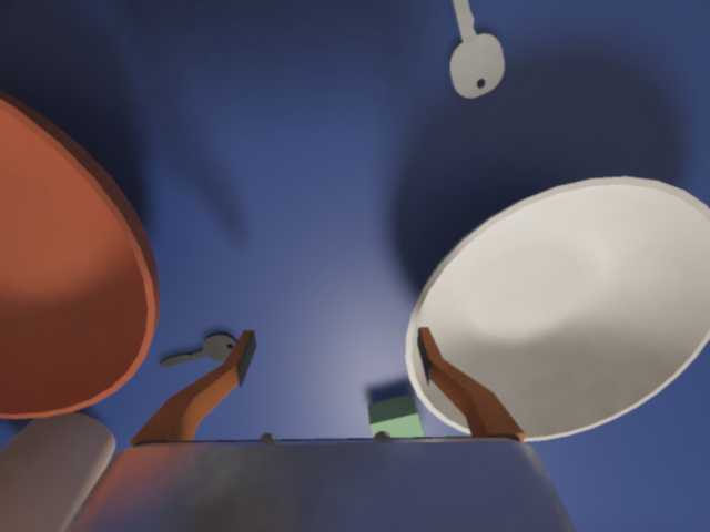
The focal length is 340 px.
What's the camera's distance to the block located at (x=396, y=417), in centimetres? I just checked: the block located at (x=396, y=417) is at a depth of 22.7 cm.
22.7
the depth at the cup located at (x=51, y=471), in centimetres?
19.8
